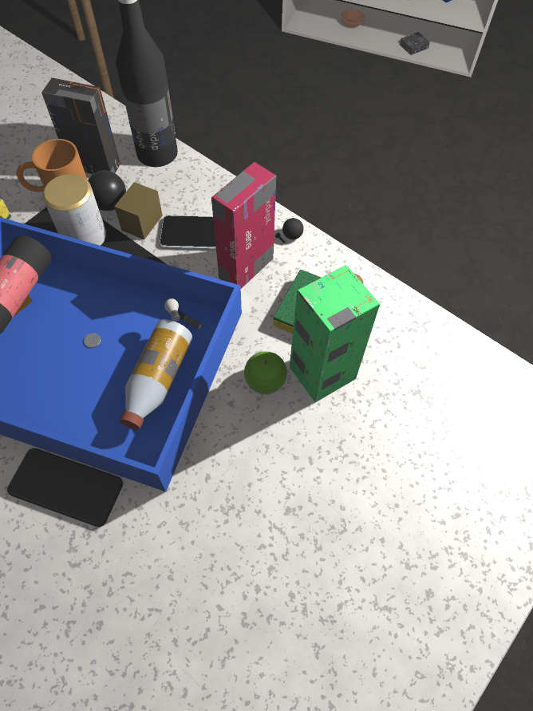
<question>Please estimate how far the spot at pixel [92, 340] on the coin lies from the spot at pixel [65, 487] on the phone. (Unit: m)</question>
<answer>0.227</answer>
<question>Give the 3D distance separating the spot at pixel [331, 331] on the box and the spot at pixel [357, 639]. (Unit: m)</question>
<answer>0.37</answer>
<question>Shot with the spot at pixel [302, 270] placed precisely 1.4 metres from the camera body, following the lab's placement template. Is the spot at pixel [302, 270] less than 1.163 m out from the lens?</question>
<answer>no</answer>
